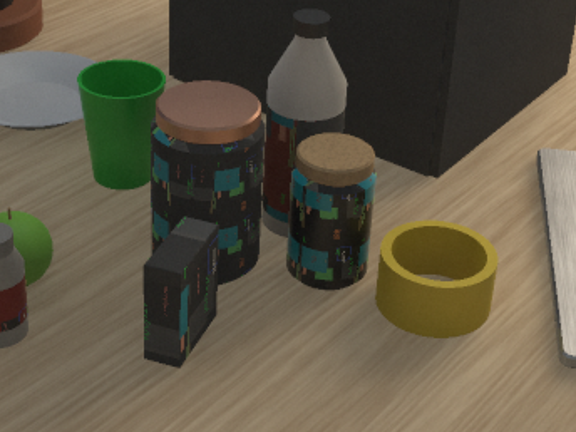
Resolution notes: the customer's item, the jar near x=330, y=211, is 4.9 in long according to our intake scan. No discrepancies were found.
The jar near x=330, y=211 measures 2.5 in across.
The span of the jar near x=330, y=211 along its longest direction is 4.9 in.
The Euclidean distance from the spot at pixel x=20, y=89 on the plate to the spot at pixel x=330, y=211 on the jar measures 17.5 in.
